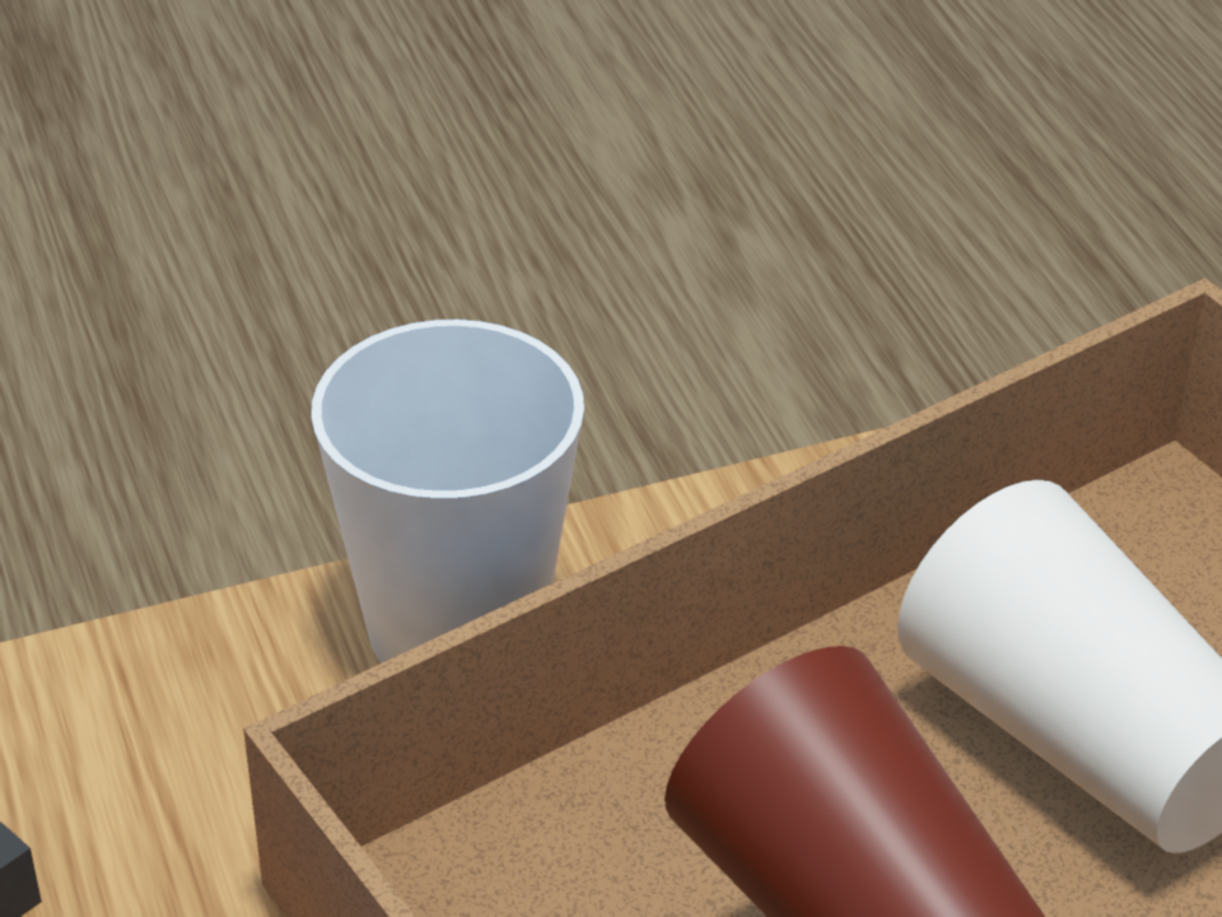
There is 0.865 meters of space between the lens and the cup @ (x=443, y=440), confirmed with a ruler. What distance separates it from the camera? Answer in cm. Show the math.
Distance from the camera ≈ 86.5 cm (as stated)
There's nothing to calculate: the depth is 86.5 cm.
